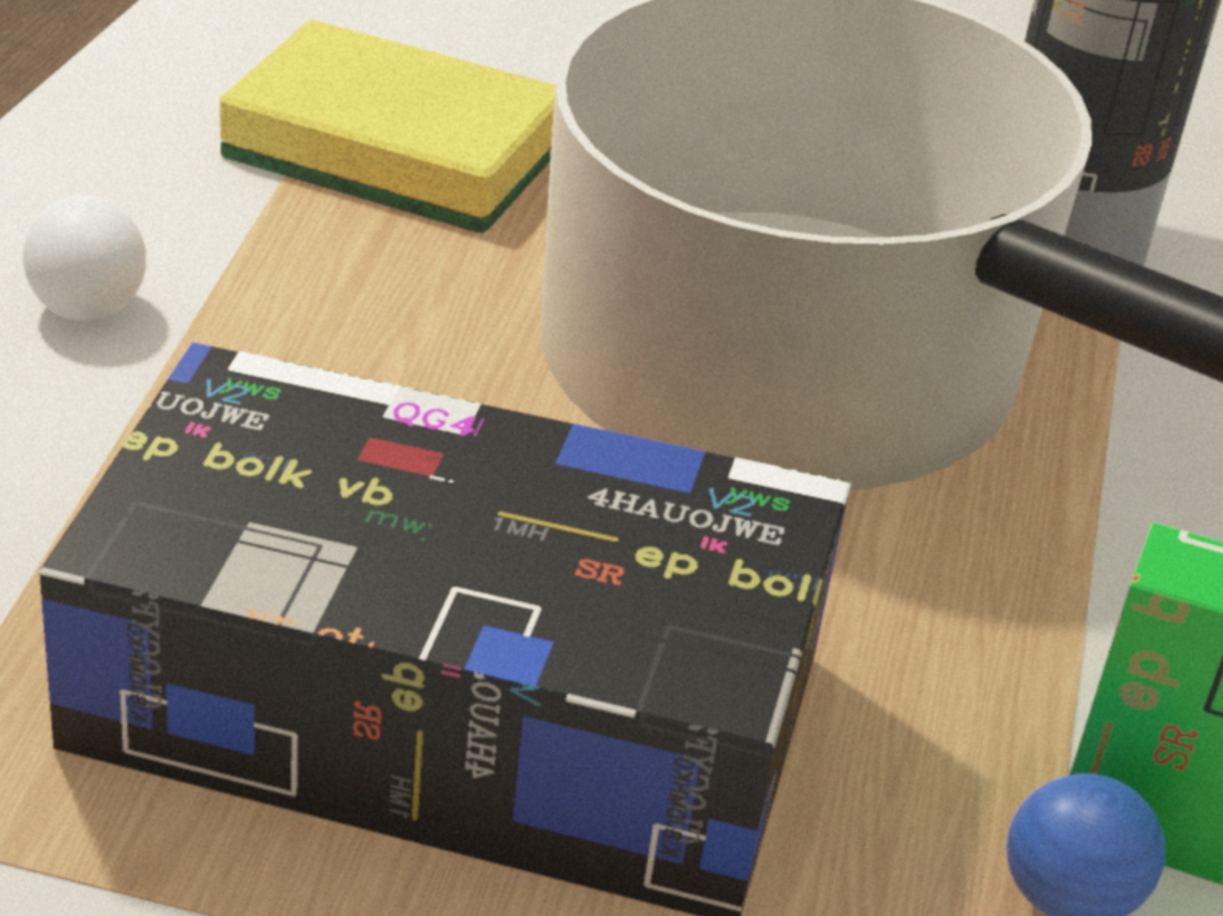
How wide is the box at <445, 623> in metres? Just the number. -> 0.129
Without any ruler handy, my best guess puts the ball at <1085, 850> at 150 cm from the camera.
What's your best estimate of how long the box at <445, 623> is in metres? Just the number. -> 0.199
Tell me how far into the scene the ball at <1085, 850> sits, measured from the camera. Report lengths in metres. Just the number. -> 0.614
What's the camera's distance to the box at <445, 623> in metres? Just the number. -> 0.623
